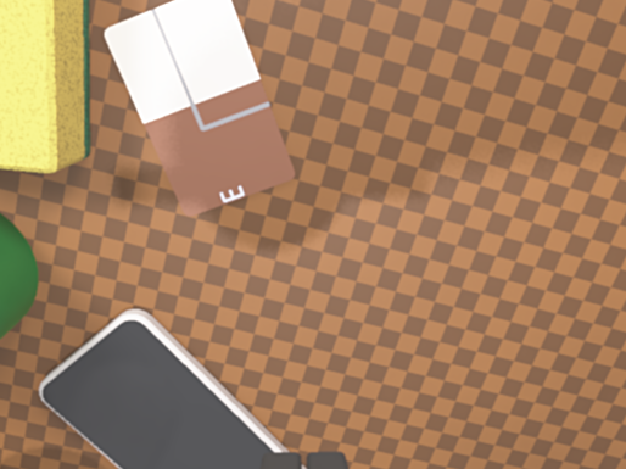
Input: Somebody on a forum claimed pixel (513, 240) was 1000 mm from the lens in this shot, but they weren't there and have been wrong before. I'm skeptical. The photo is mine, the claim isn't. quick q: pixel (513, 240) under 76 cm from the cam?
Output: yep
